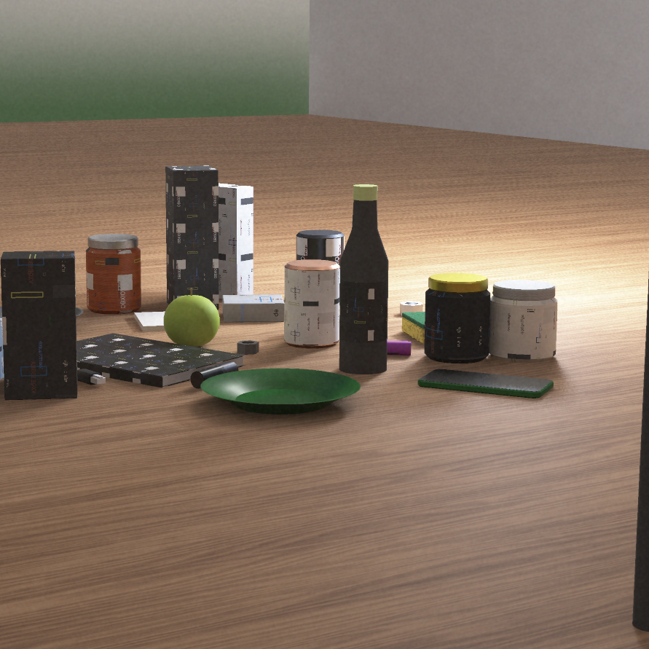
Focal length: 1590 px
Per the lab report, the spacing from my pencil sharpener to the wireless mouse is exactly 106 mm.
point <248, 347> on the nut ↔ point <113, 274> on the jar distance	349 mm
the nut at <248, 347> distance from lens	2076 mm
